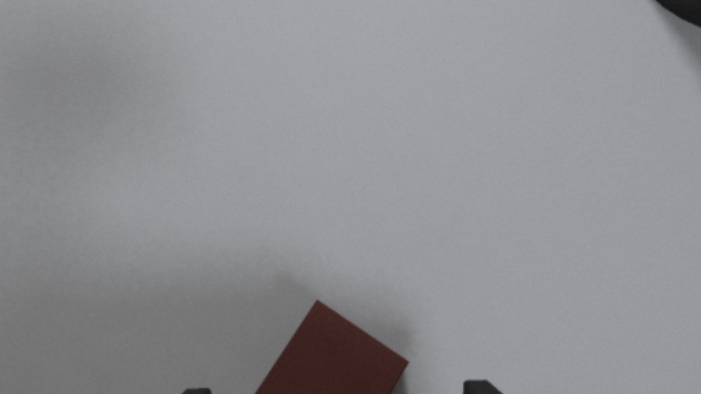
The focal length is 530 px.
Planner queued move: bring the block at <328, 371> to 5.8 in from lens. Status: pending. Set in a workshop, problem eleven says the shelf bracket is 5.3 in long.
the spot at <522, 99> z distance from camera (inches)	7.5
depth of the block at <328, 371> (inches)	5.4
